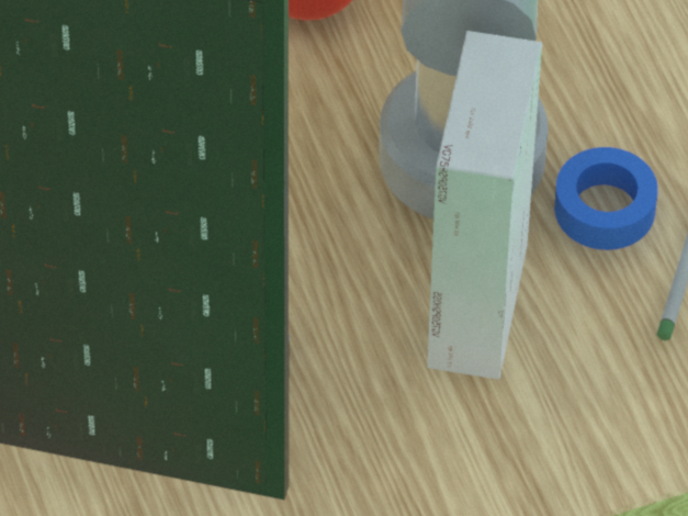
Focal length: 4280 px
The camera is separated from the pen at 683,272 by 2.19 metres.
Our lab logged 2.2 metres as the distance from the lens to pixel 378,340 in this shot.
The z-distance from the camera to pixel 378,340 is 2.2 metres.
